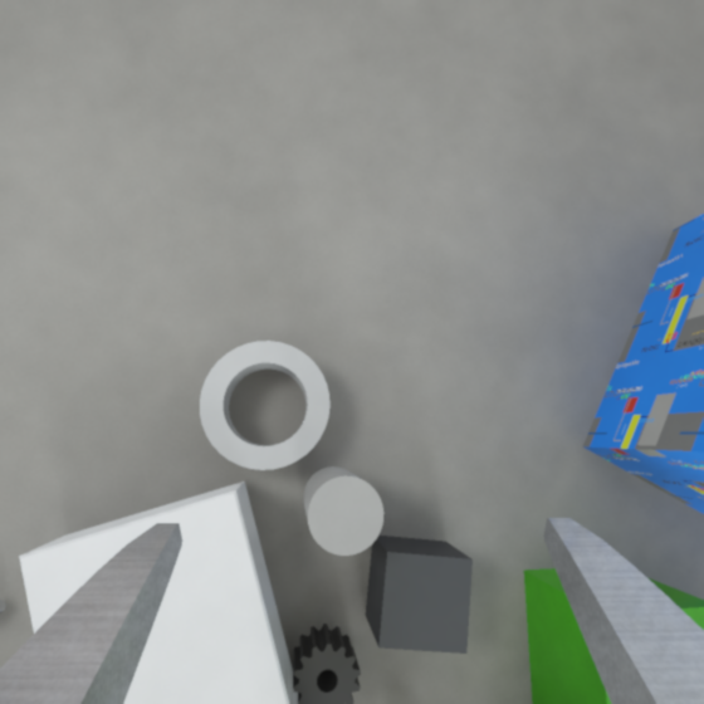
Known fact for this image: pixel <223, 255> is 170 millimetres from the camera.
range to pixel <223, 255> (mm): 170
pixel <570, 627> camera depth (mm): 138
